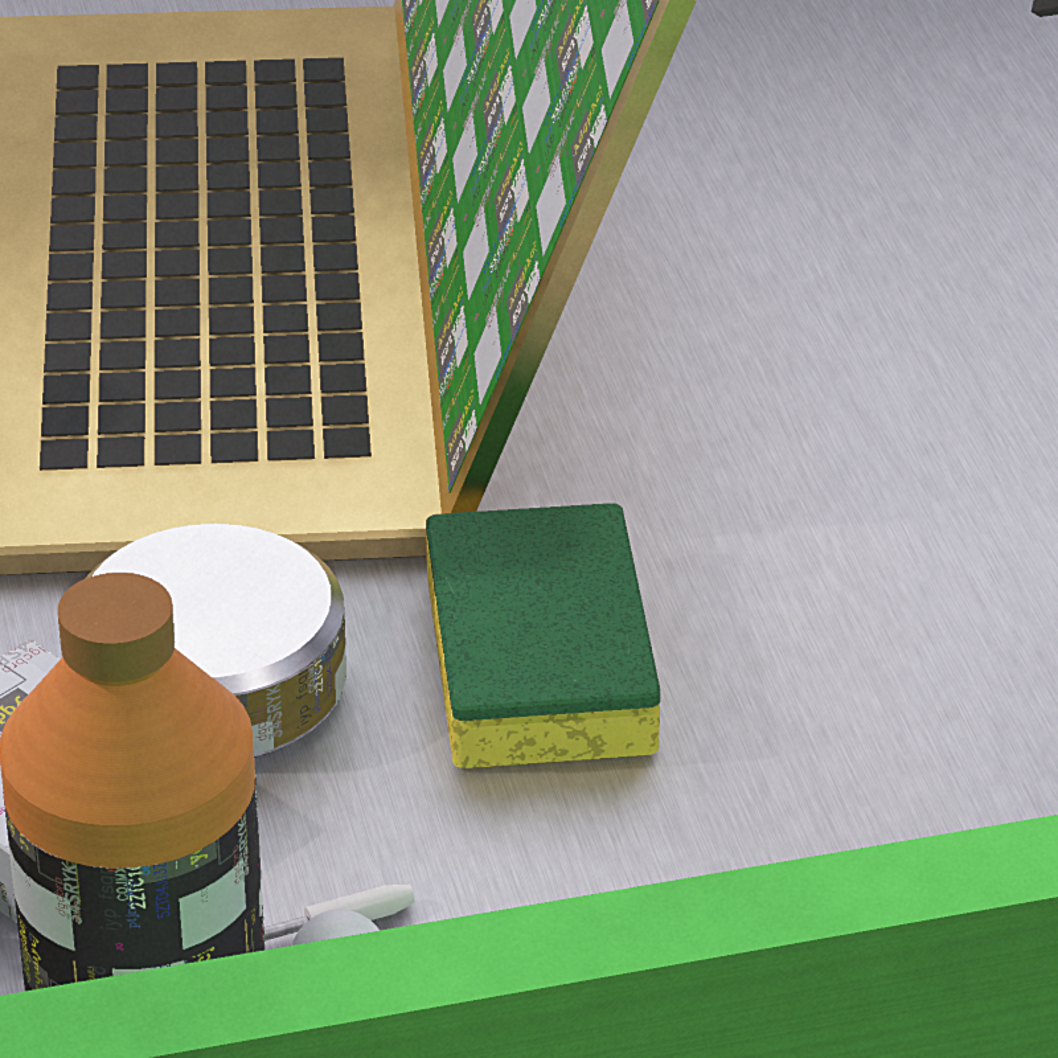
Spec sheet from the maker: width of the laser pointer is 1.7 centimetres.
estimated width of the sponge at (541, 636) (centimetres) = 7
